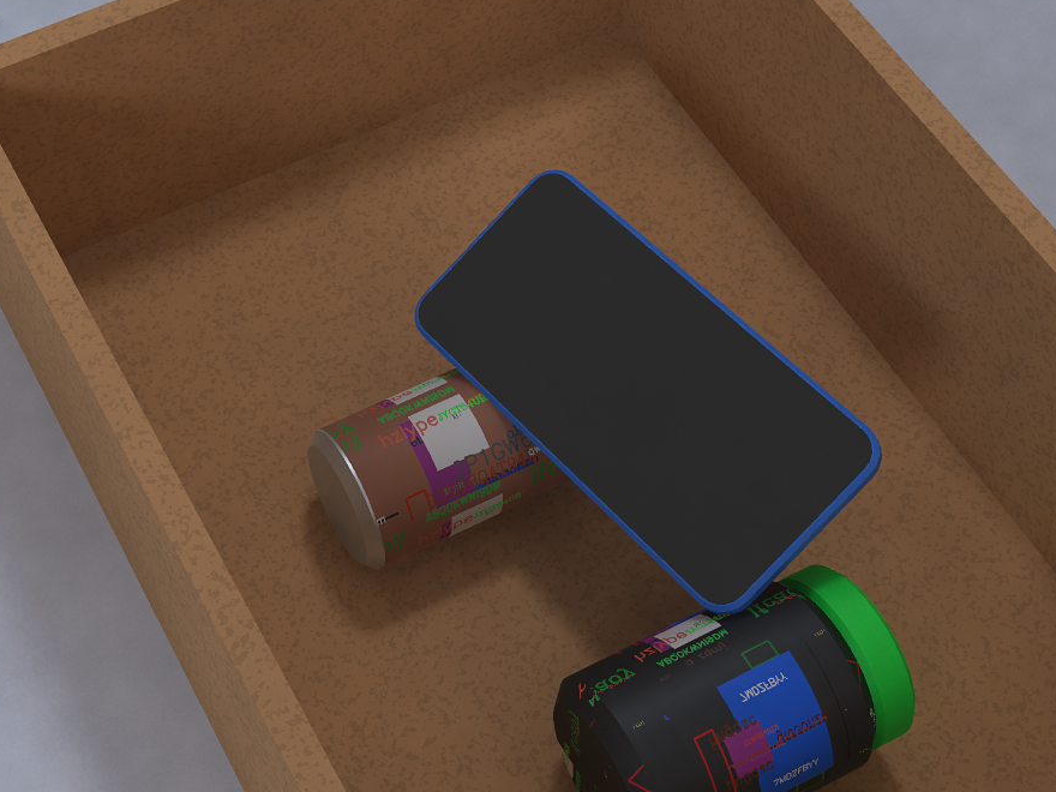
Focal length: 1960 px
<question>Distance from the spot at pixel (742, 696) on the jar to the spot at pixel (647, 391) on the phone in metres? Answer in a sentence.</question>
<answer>The straight-line distance between the spot at pixel (647, 391) on the phone and the spot at pixel (742, 696) on the jar is 0.106 m.</answer>
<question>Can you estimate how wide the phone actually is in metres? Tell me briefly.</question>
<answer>The width across the phone works out to 0.076 m.</answer>
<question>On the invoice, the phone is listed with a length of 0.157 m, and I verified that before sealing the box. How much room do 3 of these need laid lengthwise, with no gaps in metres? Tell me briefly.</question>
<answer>That comes to 0.471 m.</answer>
